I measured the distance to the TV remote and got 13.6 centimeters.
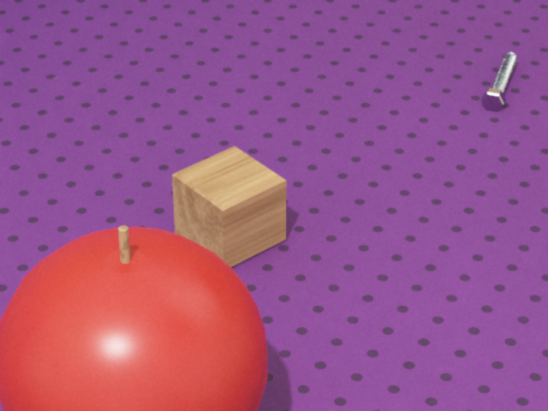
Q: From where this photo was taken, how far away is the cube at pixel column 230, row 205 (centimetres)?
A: 47.5 centimetres.
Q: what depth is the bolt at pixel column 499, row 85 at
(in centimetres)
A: 57.3 centimetres.
